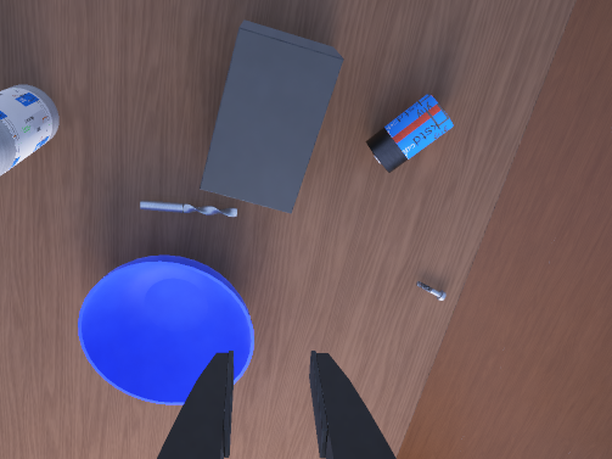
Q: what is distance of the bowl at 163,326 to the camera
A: around 52 cm
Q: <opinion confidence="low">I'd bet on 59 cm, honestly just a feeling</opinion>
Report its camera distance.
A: around 52 cm
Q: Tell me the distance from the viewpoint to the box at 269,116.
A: around 37 cm
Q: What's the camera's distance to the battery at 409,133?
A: around 42.1 cm
